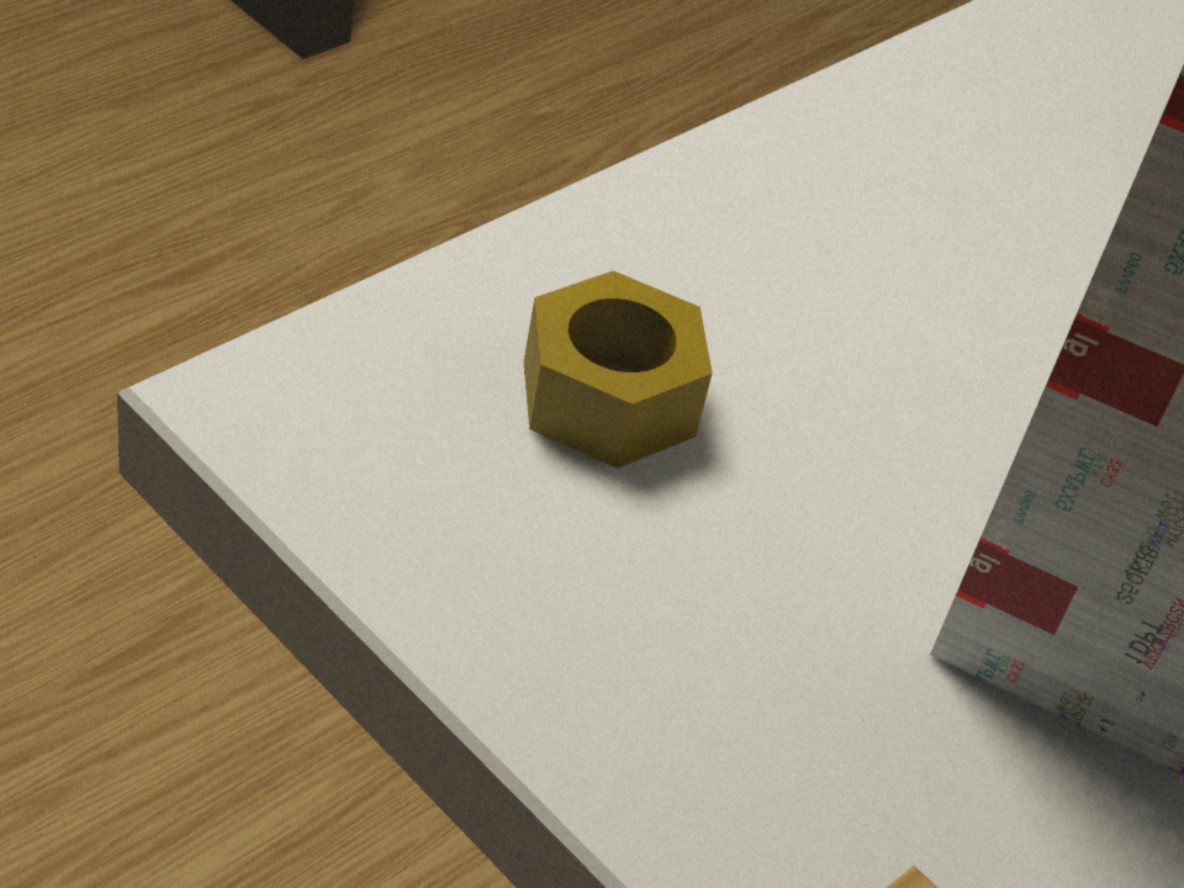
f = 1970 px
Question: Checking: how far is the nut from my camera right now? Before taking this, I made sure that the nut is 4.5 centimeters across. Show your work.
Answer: True span ≈ 4.5 cm (from the question)
Edges: (527, 345), (705, 393)
Span in pixels = sqrt((705 - 527)^2 + (393 - 345)^2) = 184 px
Depth = focal length * true span / span in pixels = 1970 * 4.5 / 184 = 48.2 cm
